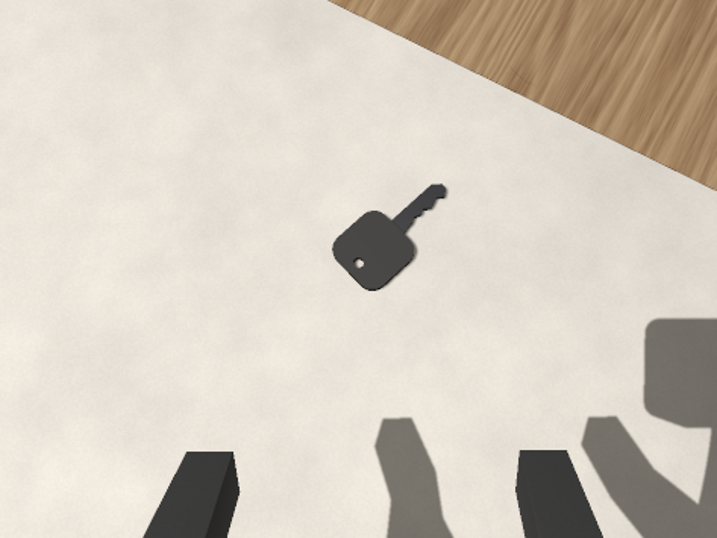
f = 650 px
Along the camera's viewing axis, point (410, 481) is 9 in out.
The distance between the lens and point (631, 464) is 8.9 in.
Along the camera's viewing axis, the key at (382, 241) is 9.7 in out.
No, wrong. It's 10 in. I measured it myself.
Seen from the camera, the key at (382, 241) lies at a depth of 10 in.
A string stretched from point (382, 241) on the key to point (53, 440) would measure 5.5 in.
